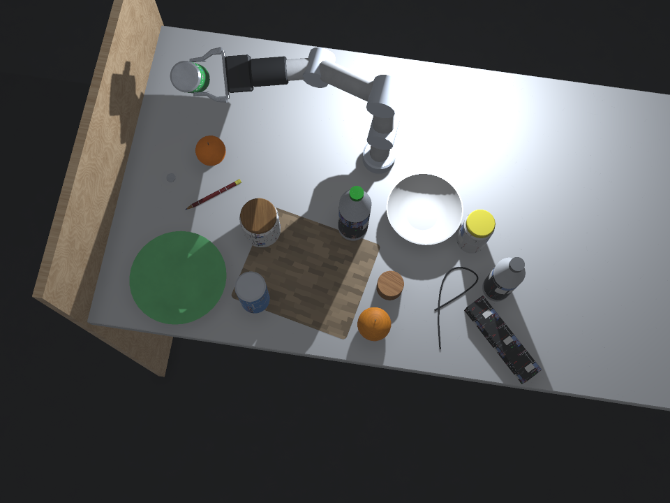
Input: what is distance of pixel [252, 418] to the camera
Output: I'd estimate 2.43 meters.
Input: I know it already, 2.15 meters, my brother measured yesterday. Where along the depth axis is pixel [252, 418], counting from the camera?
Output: That's given as 2.15 meters.
